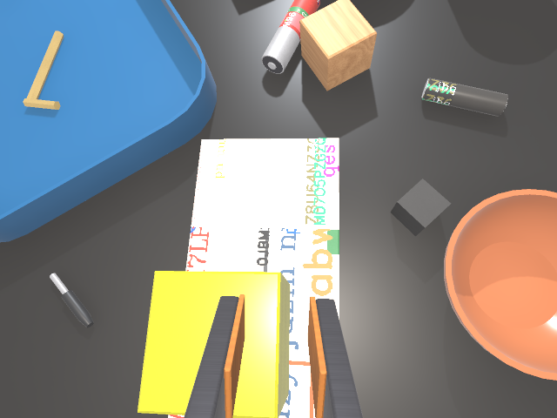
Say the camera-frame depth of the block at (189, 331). Roughly 5.8 in from the viewpoint.
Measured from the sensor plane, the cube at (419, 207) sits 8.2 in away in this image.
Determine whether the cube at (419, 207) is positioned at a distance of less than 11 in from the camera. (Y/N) Y.
